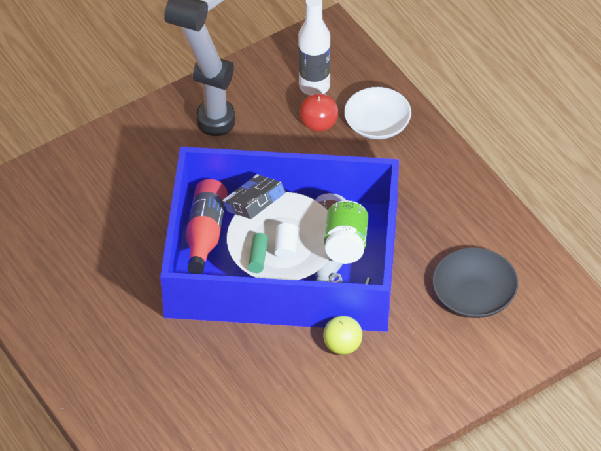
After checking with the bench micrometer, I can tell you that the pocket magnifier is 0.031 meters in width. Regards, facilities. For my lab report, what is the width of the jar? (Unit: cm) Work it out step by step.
Distance from the camera ≈ 417.1 cm
Opposite edges: (325, 230), (366, 233)
Span in pixels = √((366 - 325)² + (233 - 230)²) = 41 px
Focal length ≈ 2370 px
Real span = distance from the camera · span in pixels / focal length = 417.1 · 41 / 2370 = 7.2 cm
